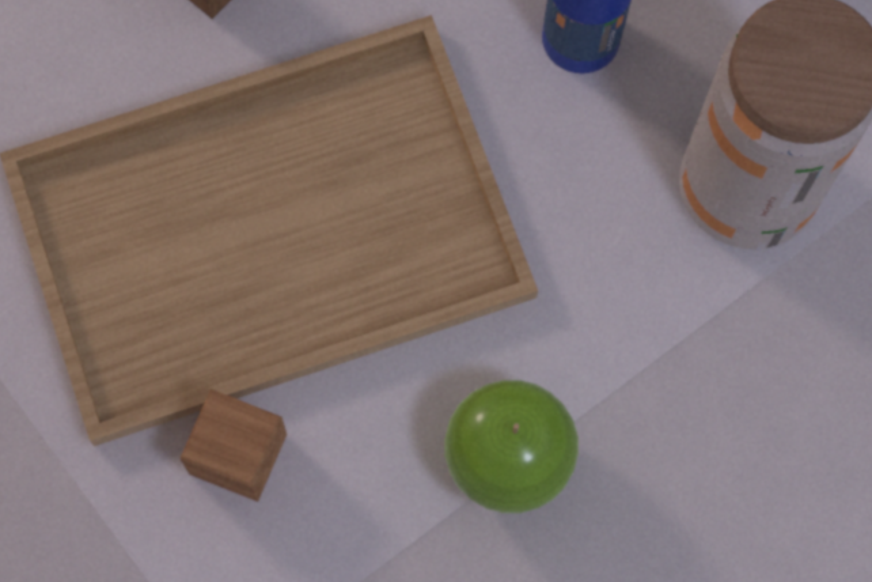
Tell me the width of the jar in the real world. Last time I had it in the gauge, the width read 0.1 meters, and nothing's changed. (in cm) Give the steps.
Real span = 10.0 cm (your figure)
No estimate is needed, so the answer is 10.0 cm.
